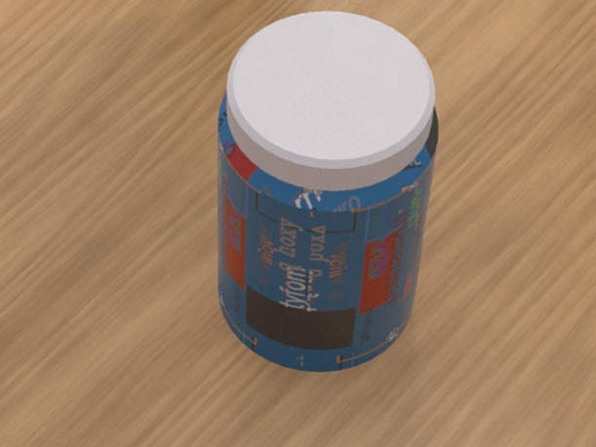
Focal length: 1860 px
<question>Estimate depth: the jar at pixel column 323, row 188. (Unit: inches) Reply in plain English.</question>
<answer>23 inches from the camera.</answer>
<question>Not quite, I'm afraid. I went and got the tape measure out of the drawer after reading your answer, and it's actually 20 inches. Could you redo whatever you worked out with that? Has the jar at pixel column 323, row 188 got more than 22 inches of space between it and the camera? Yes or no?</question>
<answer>no</answer>
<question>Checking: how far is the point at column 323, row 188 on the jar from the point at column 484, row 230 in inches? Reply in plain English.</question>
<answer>I get 5 inches.</answer>
